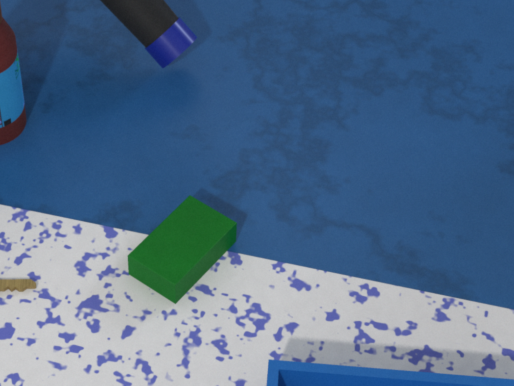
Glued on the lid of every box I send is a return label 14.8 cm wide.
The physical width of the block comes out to 3.8 cm.
